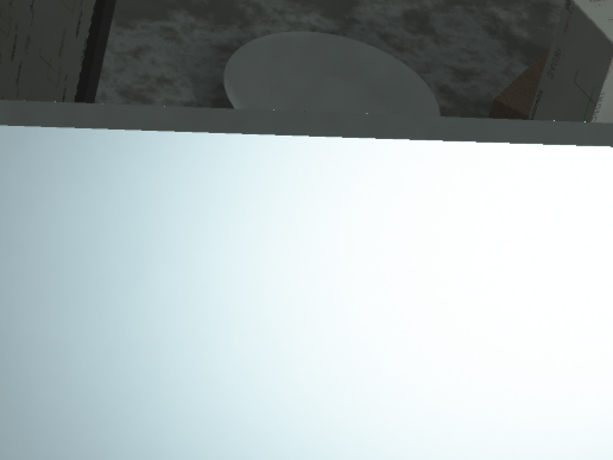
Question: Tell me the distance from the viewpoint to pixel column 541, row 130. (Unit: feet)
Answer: 5 feet

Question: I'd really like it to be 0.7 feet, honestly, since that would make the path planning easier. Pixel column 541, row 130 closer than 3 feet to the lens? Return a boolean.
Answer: false

